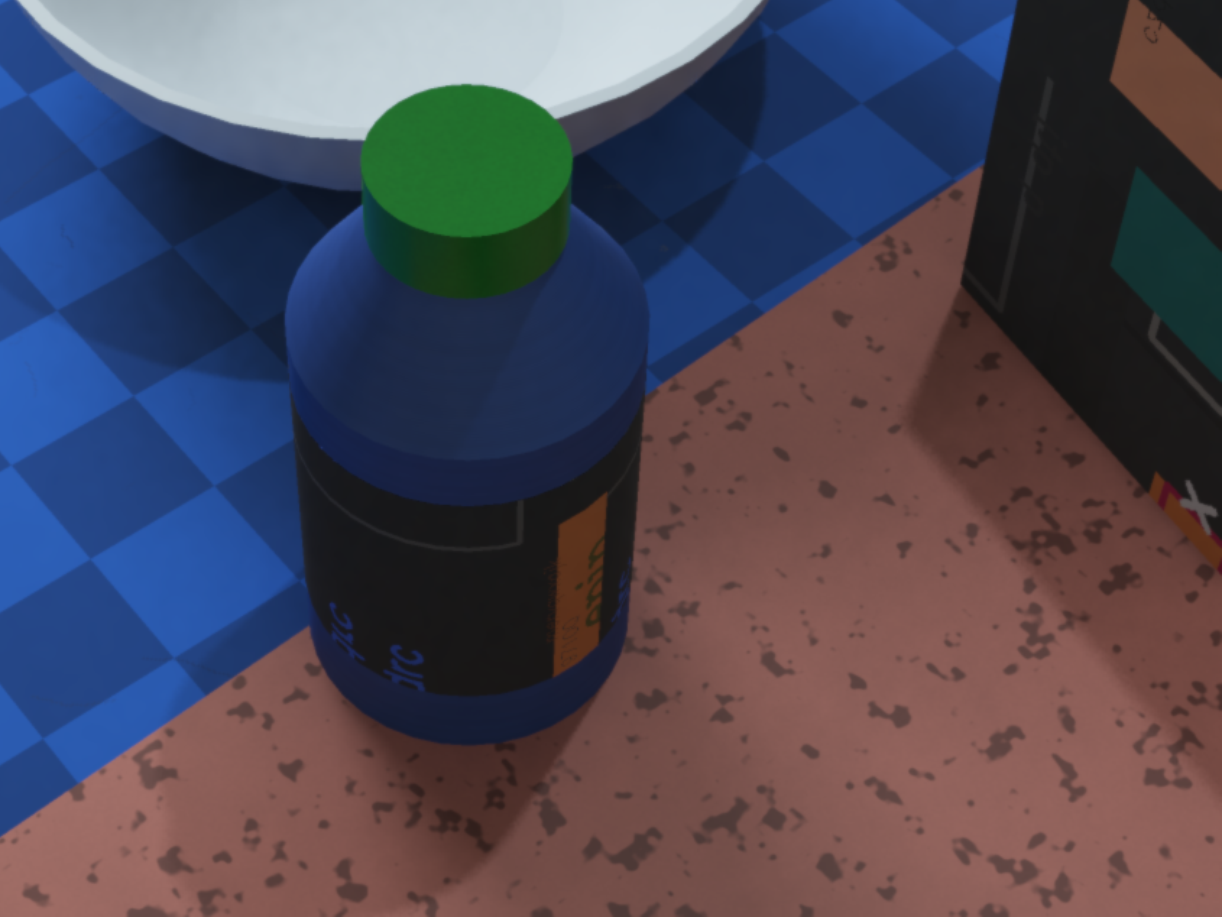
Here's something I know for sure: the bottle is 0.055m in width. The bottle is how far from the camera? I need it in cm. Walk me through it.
Real size ≈ 5.5 cm (your figure)
Endpoints: (292, 415), (642, 415)
Size in the image = 642 − 292 = 350 px
Focal length ≈ 2780 px
Depth = focal length × real size ÷ size in the image = 2780 × 5.5 ÷ 350 = 43.7 cm
